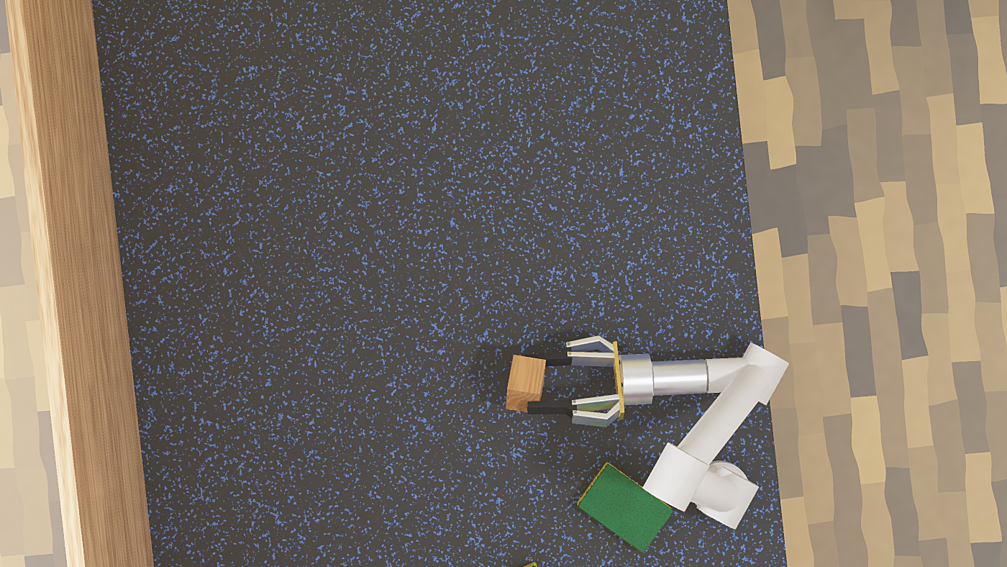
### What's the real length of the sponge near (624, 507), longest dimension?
0.11 m

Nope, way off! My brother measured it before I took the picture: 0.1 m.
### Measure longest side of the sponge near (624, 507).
0.1 m

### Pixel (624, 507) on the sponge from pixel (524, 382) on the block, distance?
0.21 m

